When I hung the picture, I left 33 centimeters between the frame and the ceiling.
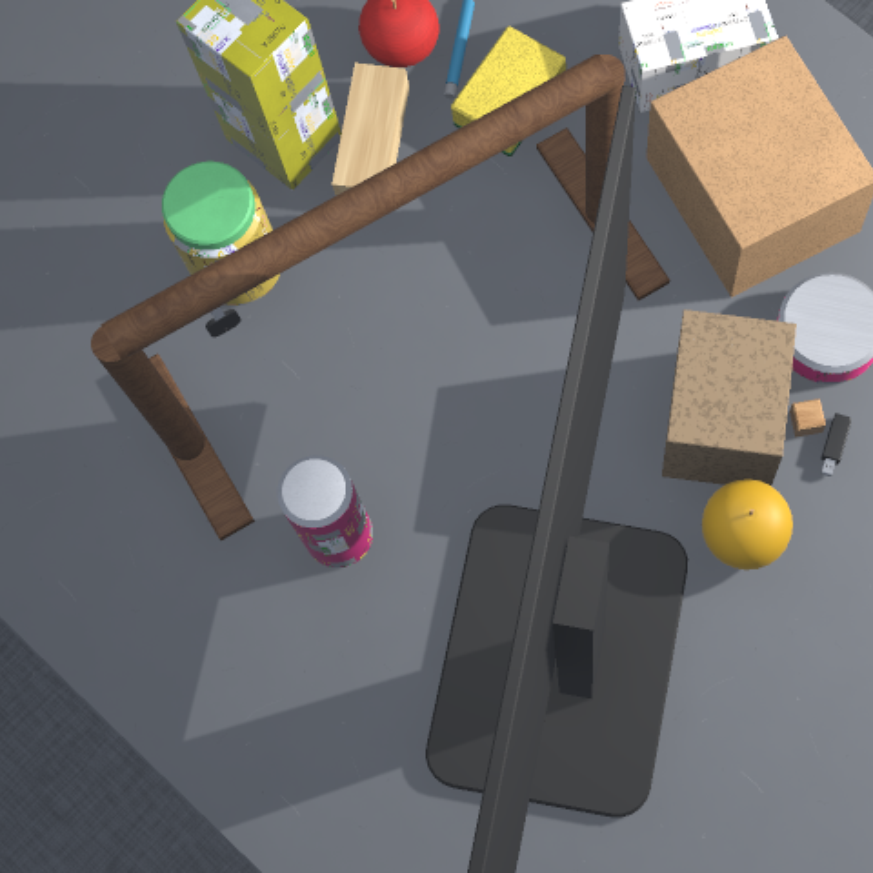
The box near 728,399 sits 129 centimeters from the camera.
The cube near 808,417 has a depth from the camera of 136 centimeters.
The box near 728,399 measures 8 centimeters across.
